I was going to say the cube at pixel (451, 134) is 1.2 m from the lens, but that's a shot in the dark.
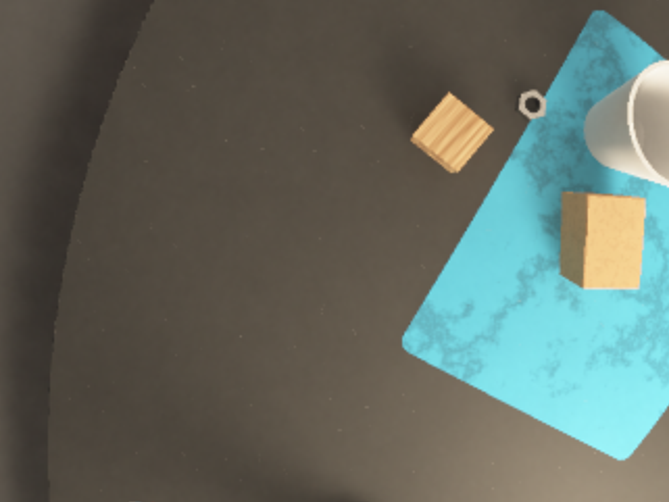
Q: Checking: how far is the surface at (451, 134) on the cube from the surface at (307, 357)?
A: Approximately 0.196 m.
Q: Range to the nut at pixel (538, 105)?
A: Depth: 0.28 m.
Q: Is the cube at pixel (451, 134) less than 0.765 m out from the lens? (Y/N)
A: Y
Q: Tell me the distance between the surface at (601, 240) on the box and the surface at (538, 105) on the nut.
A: Roughly 0.105 m in a straight line.
